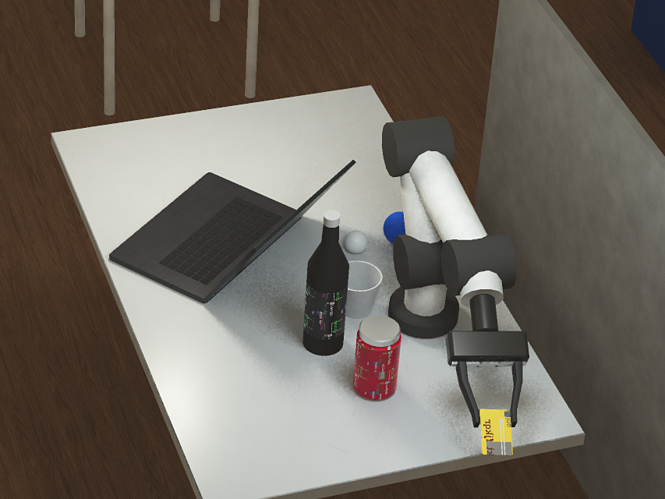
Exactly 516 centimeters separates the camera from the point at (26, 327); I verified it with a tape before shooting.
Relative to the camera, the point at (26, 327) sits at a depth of 516 centimeters.
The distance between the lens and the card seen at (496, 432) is 389 centimeters.
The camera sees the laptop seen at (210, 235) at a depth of 439 centimeters.
